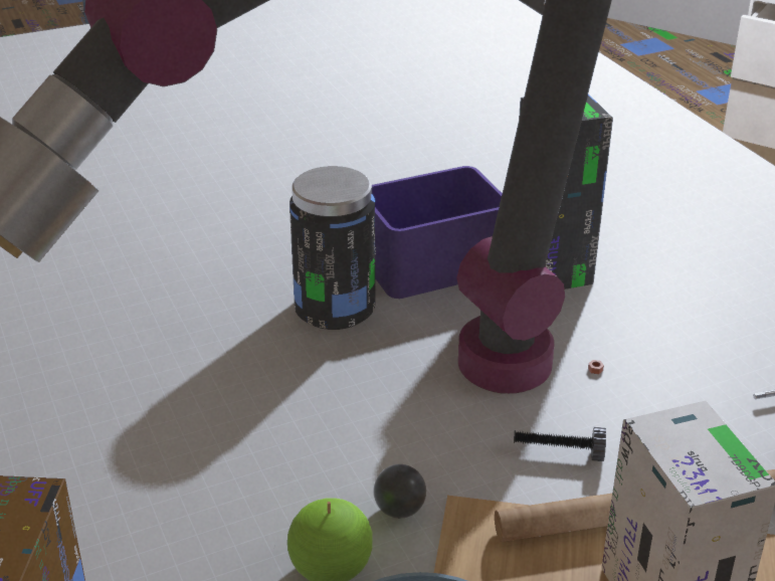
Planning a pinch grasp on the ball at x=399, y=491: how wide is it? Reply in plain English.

Measured across, the ball at x=399, y=491 comes to 41 millimetres.

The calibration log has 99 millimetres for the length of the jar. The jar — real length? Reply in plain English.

The overall length of the jar works out to 99 millimetres.

